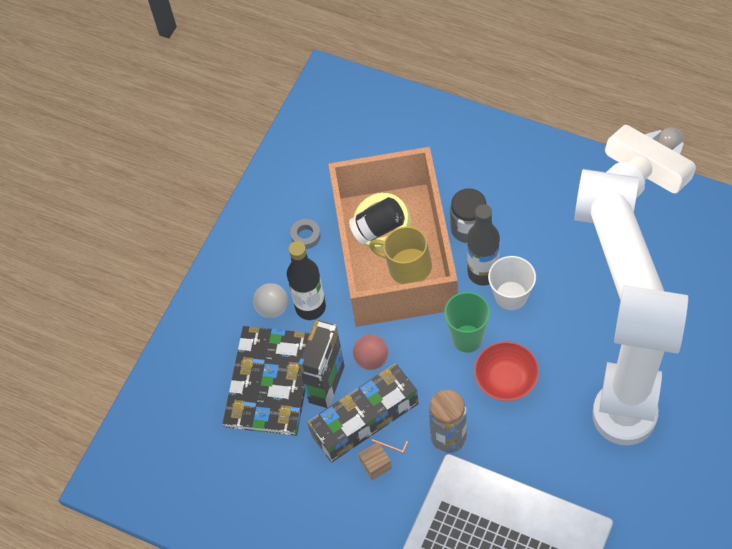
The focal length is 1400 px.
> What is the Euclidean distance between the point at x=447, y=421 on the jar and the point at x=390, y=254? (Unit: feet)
The distance is about 1.3 ft.
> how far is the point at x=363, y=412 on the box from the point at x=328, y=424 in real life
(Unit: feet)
About 0.2 ft.
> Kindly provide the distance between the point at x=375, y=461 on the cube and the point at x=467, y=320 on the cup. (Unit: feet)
It comes to 1.1 ft.
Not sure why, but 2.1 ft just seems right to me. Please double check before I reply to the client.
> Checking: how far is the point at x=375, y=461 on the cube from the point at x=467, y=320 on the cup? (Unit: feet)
About 1.1 ft.
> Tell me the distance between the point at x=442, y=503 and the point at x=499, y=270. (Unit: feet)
1.5 ft or so.
